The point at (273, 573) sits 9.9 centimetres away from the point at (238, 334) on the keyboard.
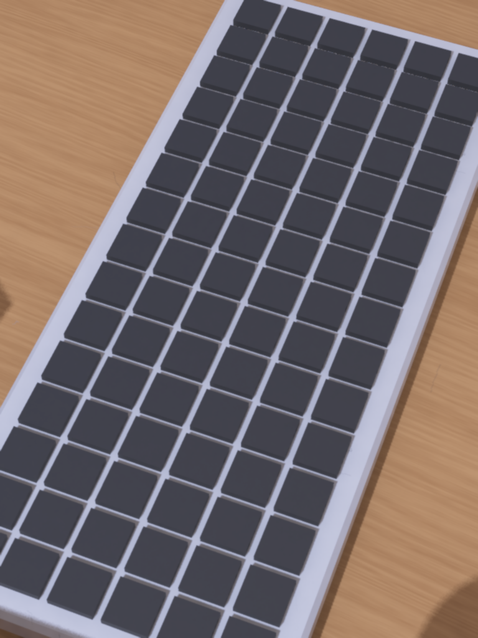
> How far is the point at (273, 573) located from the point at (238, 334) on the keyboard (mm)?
The direct distance between the point at (238, 334) on the keyboard and the point at (273, 573) works out to 99mm.
